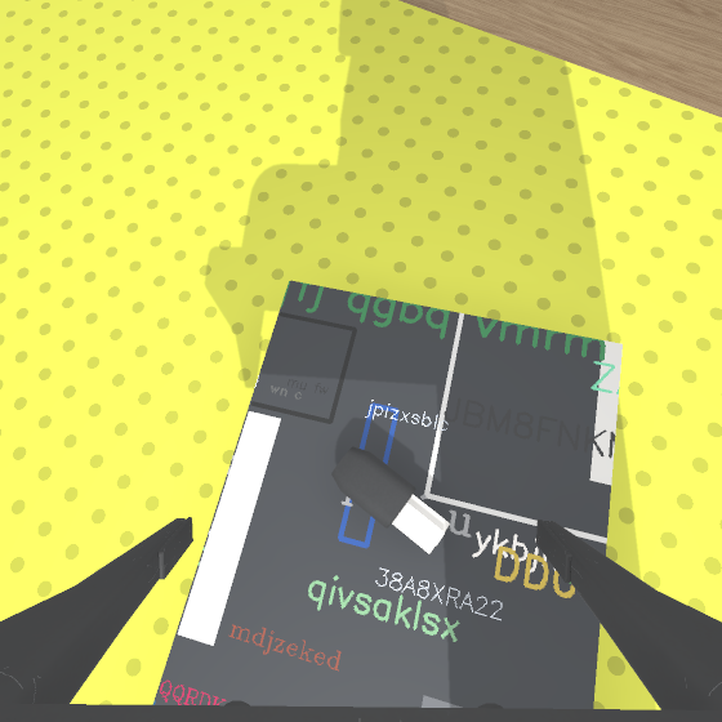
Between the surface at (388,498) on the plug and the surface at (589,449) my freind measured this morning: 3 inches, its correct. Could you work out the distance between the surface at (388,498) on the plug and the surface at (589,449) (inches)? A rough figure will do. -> 3 inches
